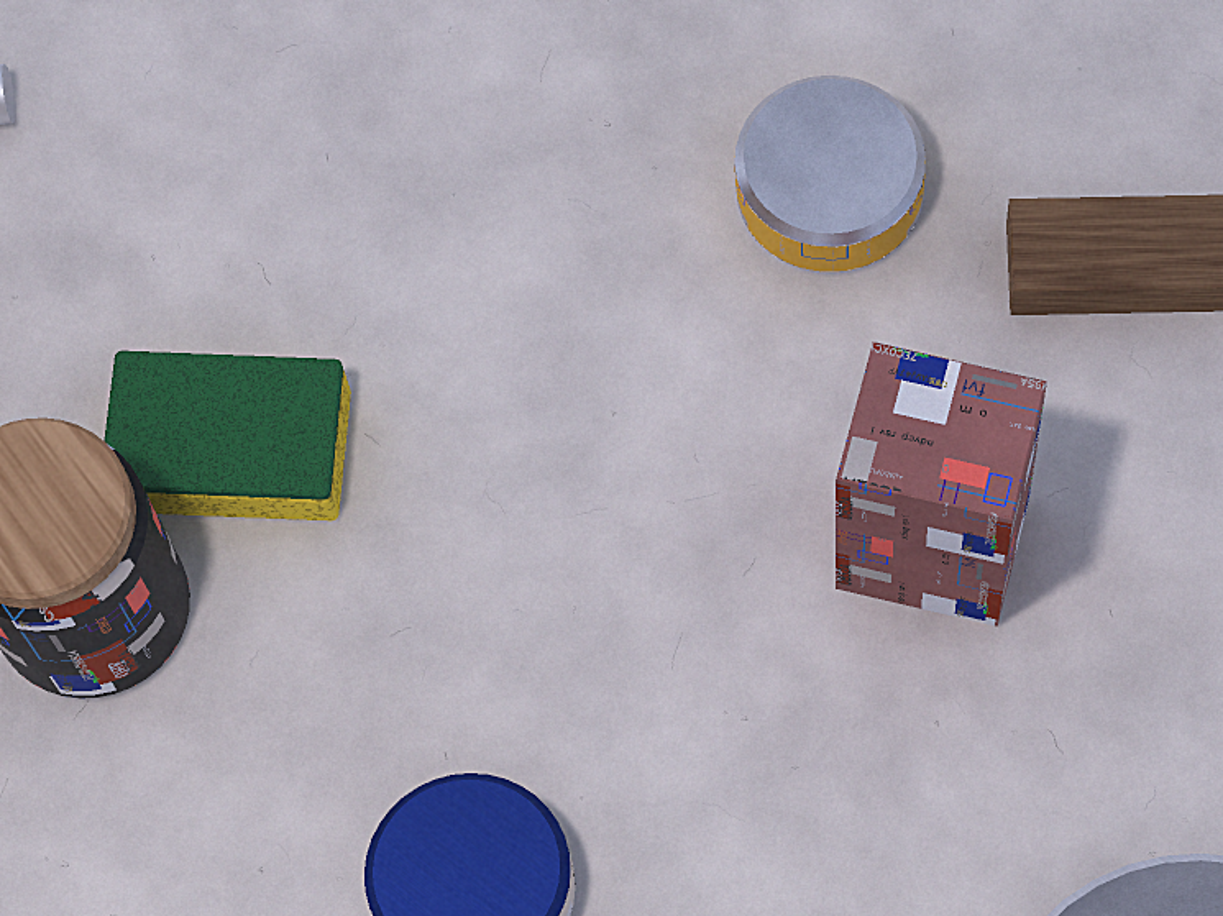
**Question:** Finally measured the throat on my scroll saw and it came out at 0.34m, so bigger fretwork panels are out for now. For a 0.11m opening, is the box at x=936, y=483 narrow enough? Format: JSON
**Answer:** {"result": true}

